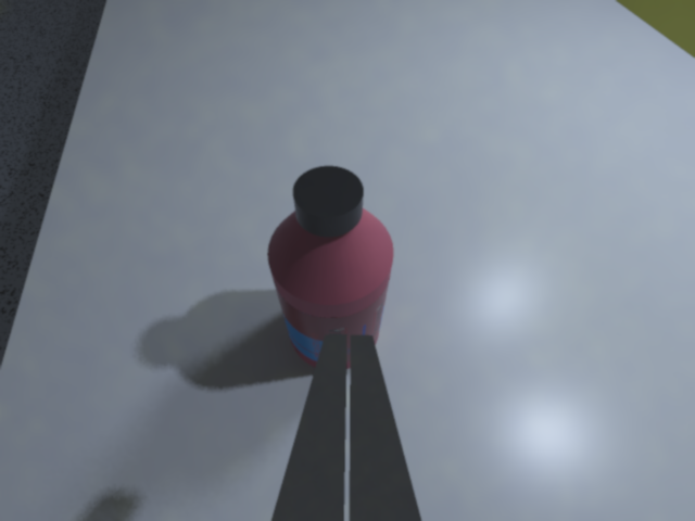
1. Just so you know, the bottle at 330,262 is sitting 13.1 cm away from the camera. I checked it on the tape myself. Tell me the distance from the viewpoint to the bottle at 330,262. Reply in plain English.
Depth: 13.1 cm.
